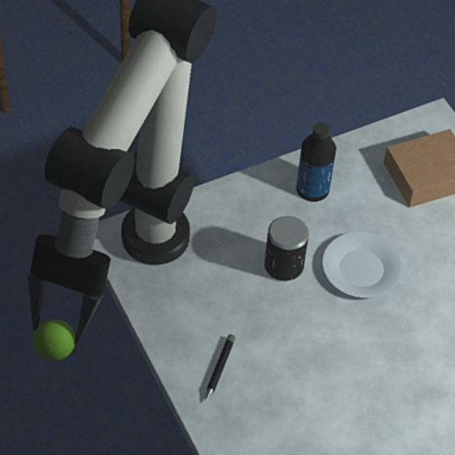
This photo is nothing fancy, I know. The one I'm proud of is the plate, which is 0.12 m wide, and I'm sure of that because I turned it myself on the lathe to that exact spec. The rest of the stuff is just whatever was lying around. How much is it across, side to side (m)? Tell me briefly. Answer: 0.12 m wide.
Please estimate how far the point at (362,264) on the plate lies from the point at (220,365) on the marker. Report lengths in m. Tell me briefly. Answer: Straight line: 0.29 m.
